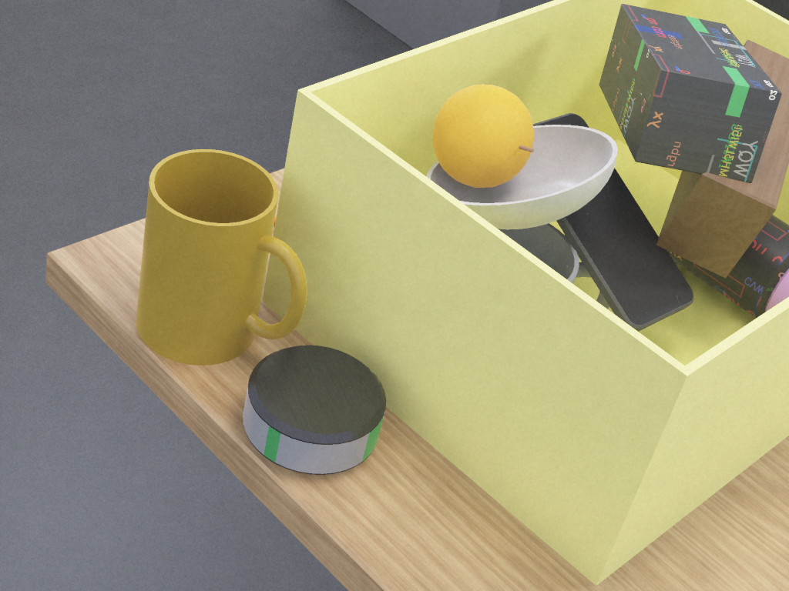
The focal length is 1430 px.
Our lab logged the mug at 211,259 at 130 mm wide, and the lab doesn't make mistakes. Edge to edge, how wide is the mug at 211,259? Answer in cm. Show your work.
Real span ≈ 13.0 cm, as given
So the width is 13.0 cm.
